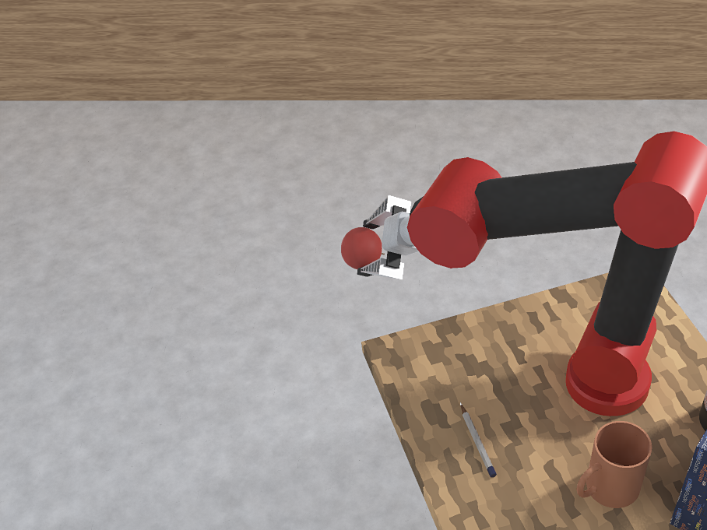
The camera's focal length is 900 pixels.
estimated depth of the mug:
128 cm
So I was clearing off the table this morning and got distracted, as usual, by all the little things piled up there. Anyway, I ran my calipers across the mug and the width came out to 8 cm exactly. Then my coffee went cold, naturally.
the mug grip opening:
8 cm
